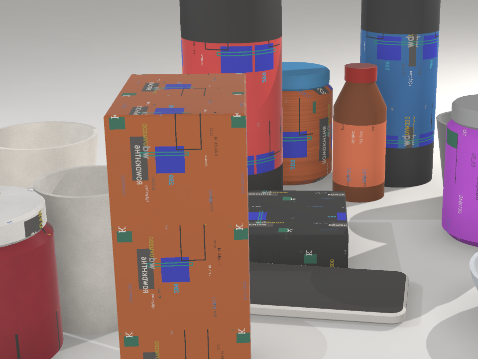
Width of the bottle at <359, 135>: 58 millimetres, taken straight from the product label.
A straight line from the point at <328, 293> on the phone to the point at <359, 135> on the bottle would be 268 millimetres long.
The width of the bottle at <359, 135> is 58 millimetres.
